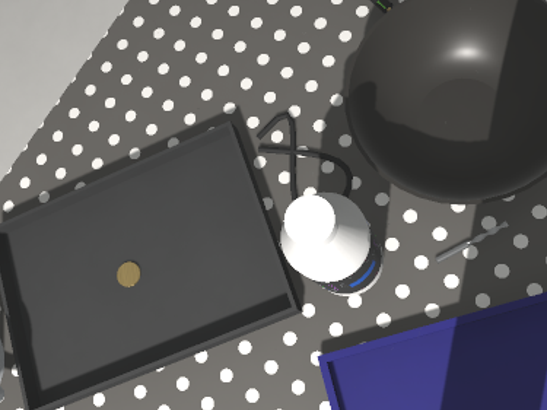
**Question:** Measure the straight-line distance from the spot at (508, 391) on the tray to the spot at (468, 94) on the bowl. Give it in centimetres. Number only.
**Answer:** 22.9

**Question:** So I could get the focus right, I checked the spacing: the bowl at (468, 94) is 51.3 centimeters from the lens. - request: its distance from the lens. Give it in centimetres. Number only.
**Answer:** 51.3

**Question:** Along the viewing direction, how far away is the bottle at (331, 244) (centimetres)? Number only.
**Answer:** 38.6

